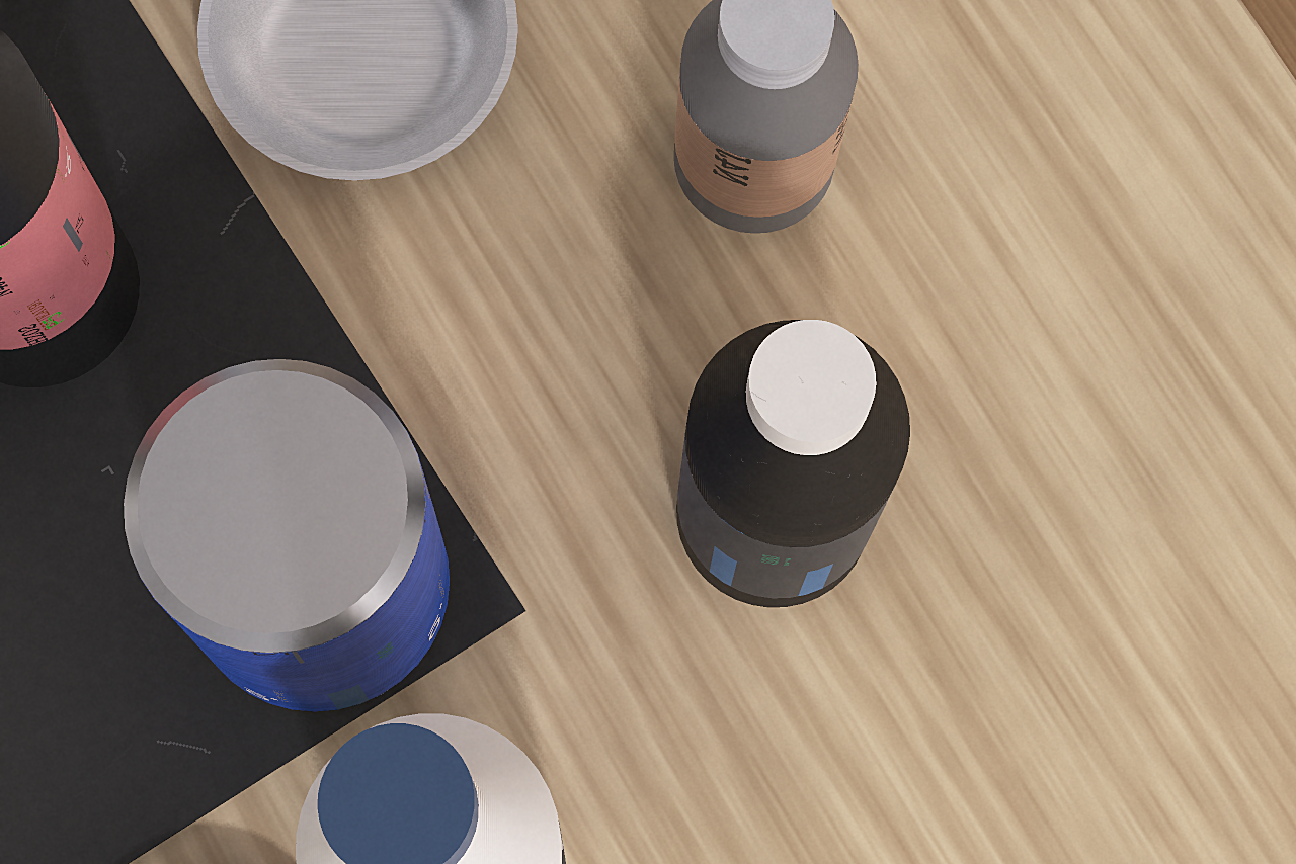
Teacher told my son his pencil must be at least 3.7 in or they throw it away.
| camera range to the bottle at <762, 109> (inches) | 26.9 |
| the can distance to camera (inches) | 24.6 |
